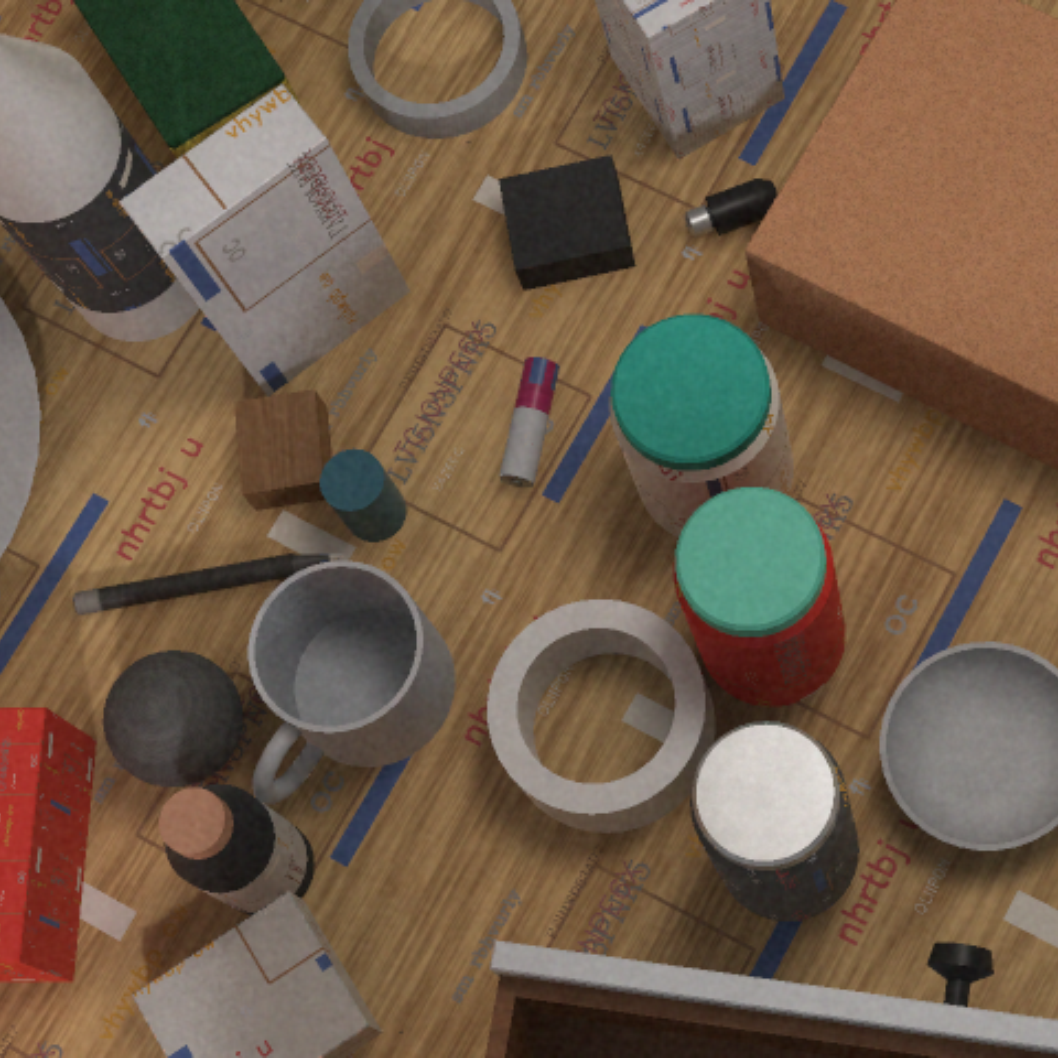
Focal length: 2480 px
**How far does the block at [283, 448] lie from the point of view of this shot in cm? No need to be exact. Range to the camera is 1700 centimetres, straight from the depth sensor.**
About 126 centimetres, going by the photo. Is 1700 centimetres a typo?

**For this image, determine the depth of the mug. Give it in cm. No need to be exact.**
About 124 centimetres

